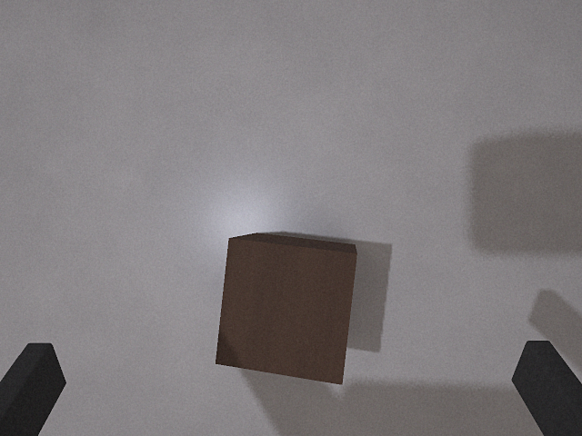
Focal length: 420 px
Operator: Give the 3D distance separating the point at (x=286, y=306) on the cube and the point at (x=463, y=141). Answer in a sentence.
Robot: The Euclidean distance from the point at (x=286, y=306) on the cube to the point at (x=463, y=141) measures 9.8 centimetres.
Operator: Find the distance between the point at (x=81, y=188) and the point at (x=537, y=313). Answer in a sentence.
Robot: The vector from the point at (x=81, y=188) to the point at (x=537, y=313) has a length of 20.3 centimetres.
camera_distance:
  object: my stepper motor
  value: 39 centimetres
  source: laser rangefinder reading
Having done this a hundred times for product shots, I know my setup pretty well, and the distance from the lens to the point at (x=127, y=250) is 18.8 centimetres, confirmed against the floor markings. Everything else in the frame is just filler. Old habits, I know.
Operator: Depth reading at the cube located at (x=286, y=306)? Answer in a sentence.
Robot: In camera coordinates, the cube located at (x=286, y=306) has a depth of 13.5 centimetres.
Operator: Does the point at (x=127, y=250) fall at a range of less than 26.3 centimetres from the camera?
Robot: yes
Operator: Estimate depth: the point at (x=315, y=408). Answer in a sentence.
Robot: The distance from the camera to the point at (x=315, y=408) is 17.7 centimetres.
